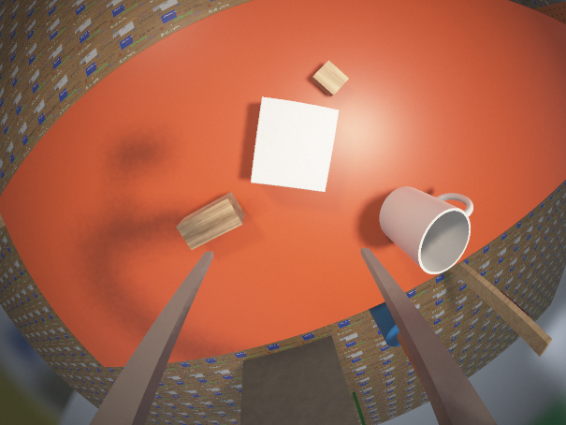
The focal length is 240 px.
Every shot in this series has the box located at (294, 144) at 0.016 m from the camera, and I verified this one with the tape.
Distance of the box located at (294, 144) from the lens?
About 0.236 m, going by the photo. Is 0.016 m a typo?
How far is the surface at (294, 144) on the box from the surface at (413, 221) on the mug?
Approx. 0.155 m
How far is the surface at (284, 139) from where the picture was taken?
Approx. 0.234 m
